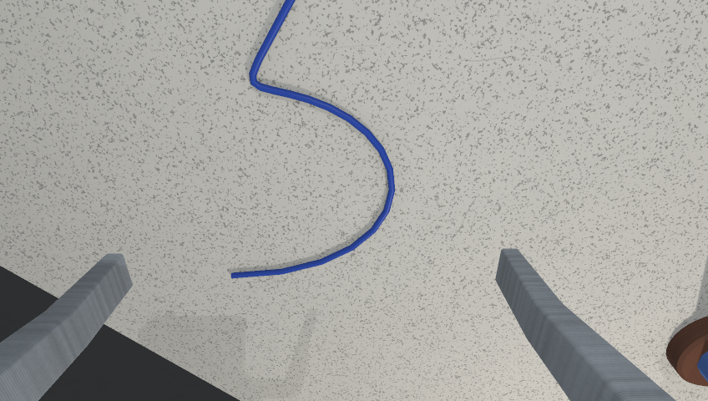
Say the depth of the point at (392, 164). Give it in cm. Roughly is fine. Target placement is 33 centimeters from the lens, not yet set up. 32 centimeters
